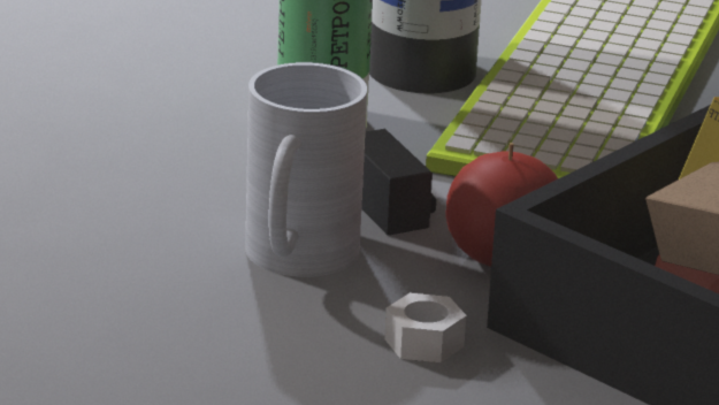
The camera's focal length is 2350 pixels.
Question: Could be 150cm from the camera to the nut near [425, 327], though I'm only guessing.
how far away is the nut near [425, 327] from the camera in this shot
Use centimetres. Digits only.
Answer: 128

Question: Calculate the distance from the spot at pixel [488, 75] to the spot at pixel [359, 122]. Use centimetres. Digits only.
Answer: 28

